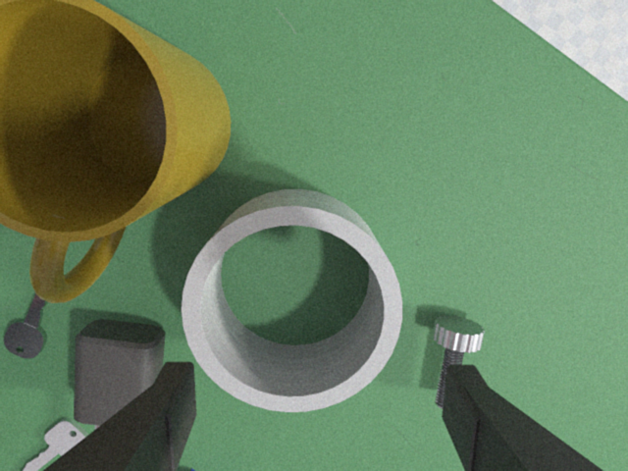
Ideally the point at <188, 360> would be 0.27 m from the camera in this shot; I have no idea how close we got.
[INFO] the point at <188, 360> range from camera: 0.25 m
